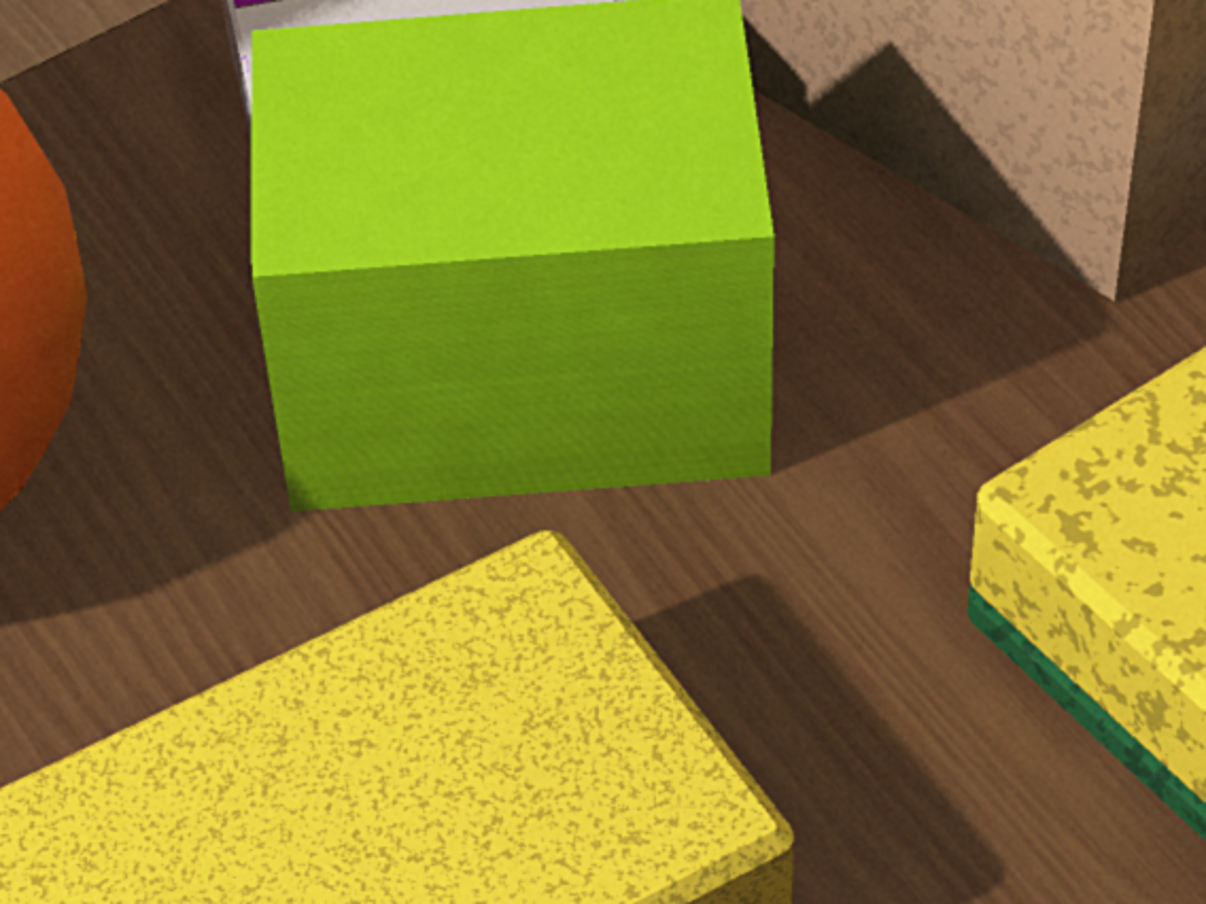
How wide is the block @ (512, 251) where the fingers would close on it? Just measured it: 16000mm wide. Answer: It looks closer to 65mm, so I'd double-check that 16000mm.
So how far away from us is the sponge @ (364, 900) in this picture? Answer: 366mm.
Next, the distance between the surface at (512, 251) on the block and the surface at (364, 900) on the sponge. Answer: 88mm.
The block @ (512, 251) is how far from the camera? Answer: 404mm.
